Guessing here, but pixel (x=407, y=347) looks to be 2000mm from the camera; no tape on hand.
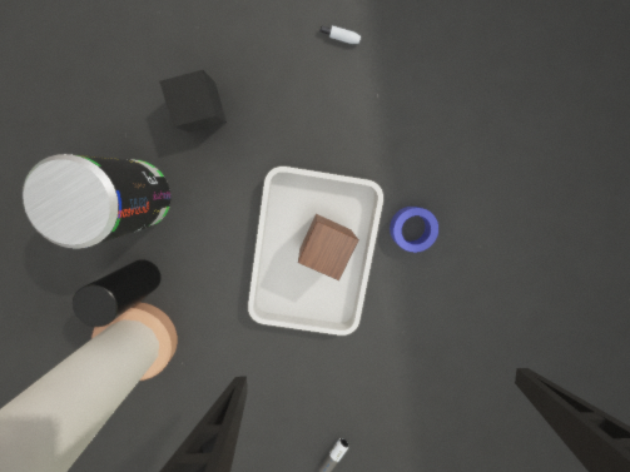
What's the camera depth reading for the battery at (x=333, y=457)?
414mm
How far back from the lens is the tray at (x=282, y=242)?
374mm
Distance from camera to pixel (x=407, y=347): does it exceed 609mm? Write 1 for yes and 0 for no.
0
